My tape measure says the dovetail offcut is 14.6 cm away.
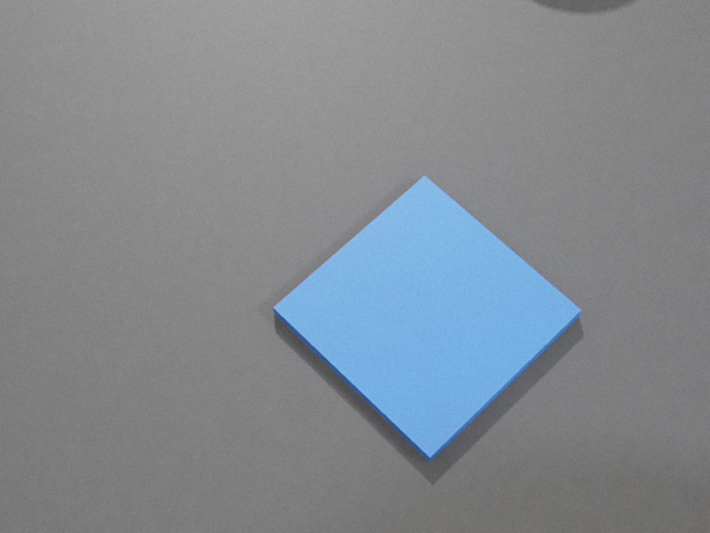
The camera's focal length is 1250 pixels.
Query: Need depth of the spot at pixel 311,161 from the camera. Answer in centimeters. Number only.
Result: 33.3
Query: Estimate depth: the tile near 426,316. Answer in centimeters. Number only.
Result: 30.8
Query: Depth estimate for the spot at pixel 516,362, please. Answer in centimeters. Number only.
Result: 30.3
